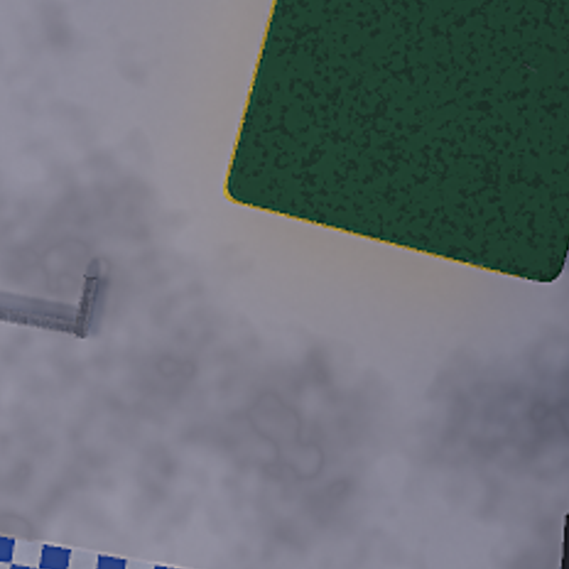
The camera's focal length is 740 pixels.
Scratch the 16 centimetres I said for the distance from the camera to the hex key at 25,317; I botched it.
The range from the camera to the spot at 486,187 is 16.5 centimetres.
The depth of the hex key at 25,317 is 18.4 centimetres.
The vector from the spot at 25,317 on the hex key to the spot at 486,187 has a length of 11.4 centimetres.
